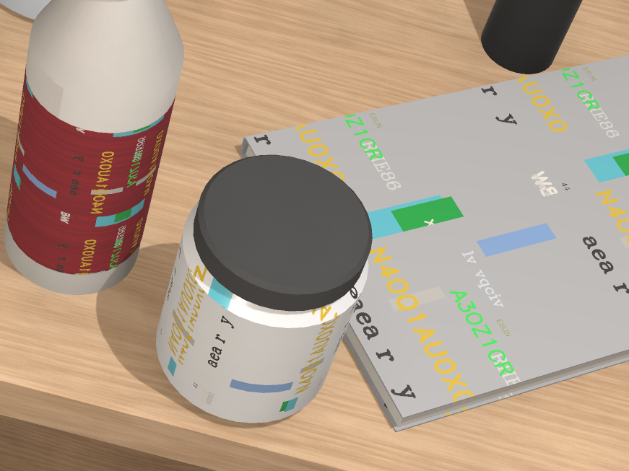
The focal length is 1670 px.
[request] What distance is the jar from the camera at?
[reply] 635 mm.
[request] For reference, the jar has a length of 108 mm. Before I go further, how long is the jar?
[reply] 108 mm.
